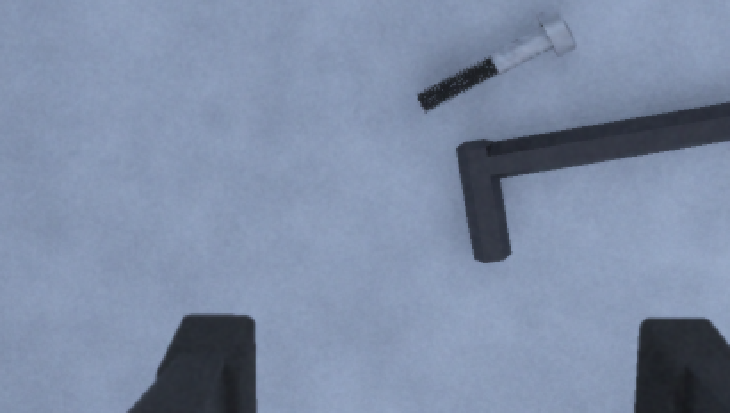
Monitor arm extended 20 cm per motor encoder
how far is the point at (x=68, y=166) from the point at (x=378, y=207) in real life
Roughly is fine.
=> Just about 8 cm.
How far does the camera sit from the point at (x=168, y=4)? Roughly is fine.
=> The camera is 26 cm from the point at (x=168, y=4).
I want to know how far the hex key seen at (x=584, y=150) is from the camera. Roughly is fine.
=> The hex key seen at (x=584, y=150) sits about 26 cm away.
